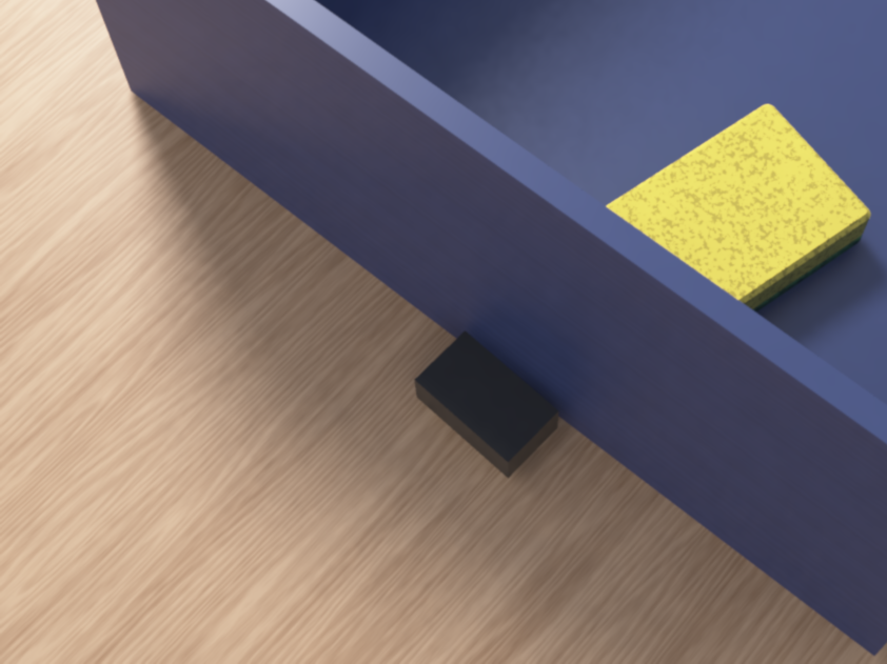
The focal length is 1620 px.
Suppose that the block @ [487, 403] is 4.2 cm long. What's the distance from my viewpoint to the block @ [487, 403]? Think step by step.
True size: about 4.2 cm (from the question)
Opposite edges: (436, 359), (536, 447)
Apparent size = sqrt((536 - 436)^2 + (447 - 359)^2) = 133 px
Depth = focal length * true size / apparent size = 1620 * 4.2 / 133 = 51.2 cm
